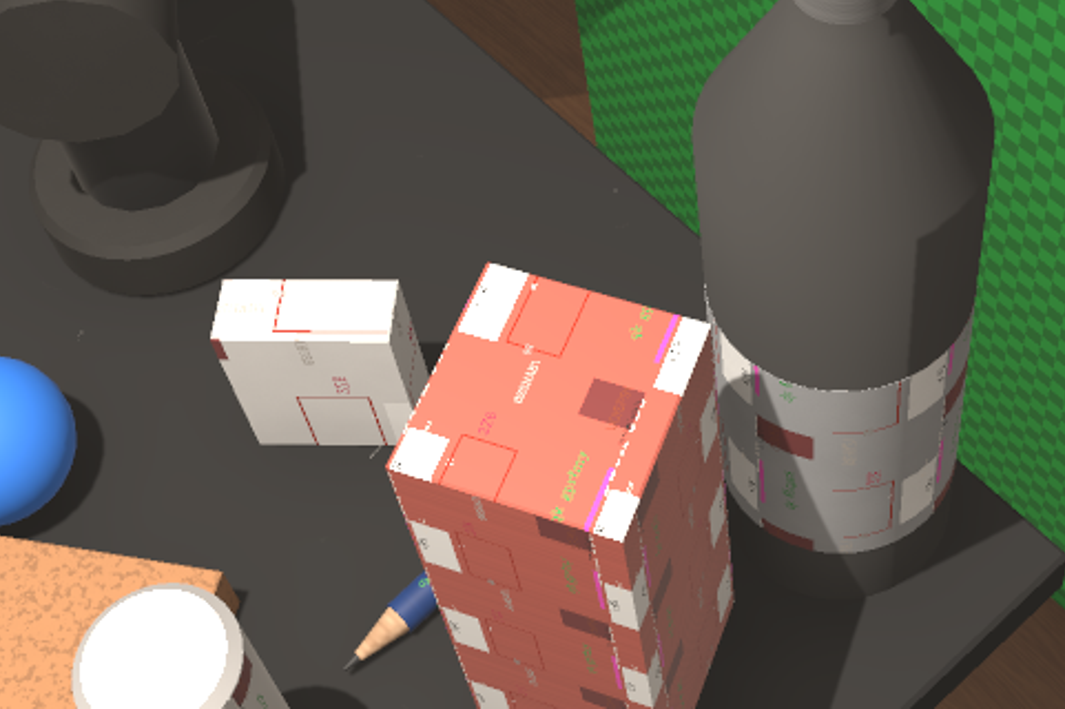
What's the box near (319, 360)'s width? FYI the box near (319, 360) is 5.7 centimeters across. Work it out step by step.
Actual size ≈ 5.7 cm (as stated)
So the width is 5.7 cm.
